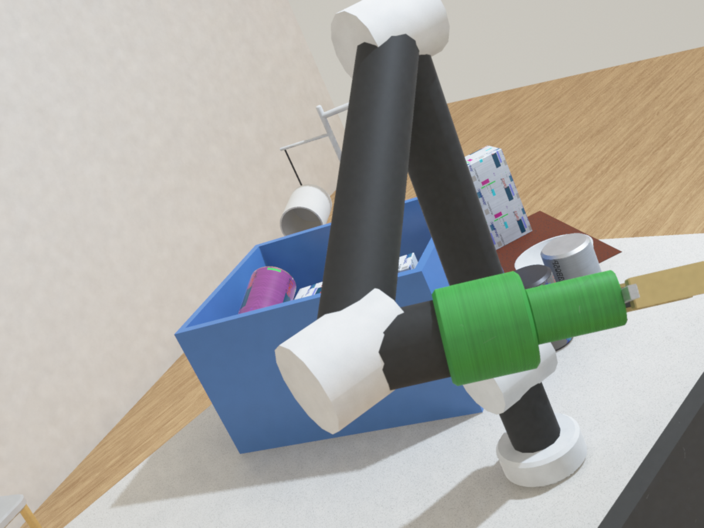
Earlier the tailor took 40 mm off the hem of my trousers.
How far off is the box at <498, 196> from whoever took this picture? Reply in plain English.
The z-distance from the camera to the box at <498, 196> is 1635 mm.
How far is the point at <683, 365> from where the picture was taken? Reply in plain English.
The point at <683, 365> is at a depth of 1087 mm.
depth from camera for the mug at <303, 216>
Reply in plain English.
The depth of the mug at <303, 216> is 1723 mm.
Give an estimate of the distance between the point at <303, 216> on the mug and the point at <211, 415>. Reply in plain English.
Straight-line distance, the point at <303, 216> on the mug to the point at <211, 415>: 431 mm.
